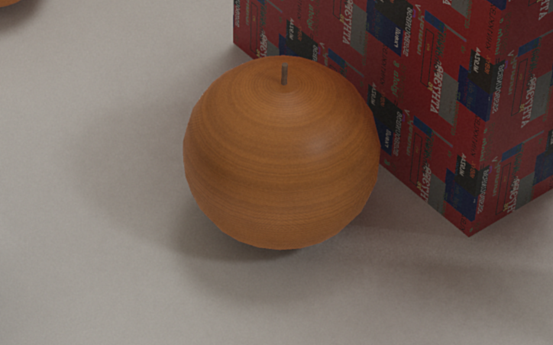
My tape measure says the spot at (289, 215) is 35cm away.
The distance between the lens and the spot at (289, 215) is 35cm.
